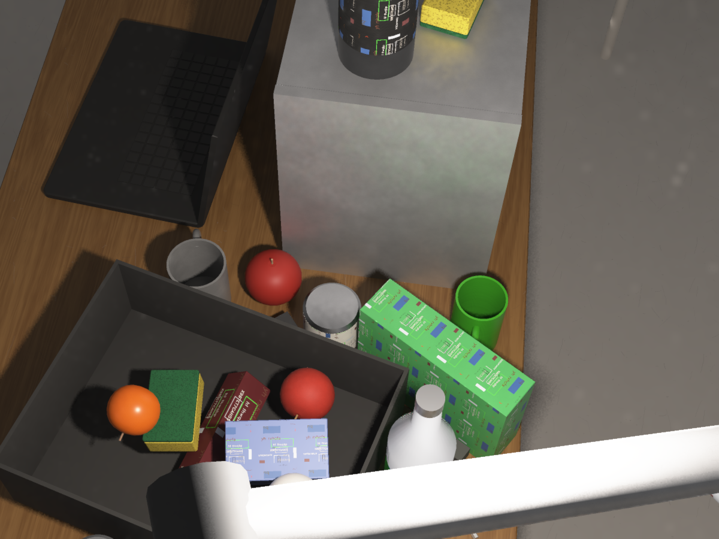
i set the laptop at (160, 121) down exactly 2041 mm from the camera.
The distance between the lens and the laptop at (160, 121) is 2041 mm.
